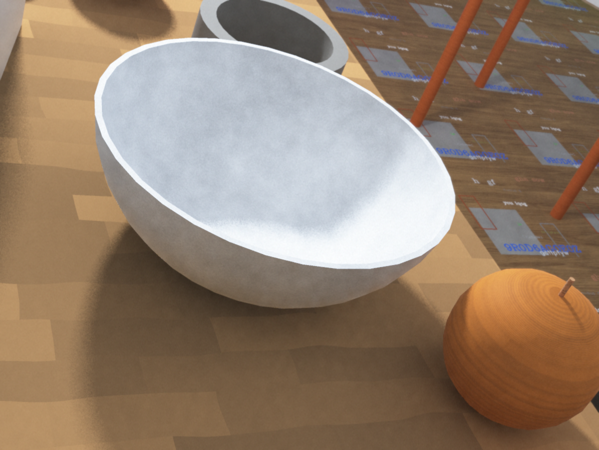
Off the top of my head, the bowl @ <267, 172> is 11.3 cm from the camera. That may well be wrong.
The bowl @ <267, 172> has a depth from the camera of 49.6 cm.
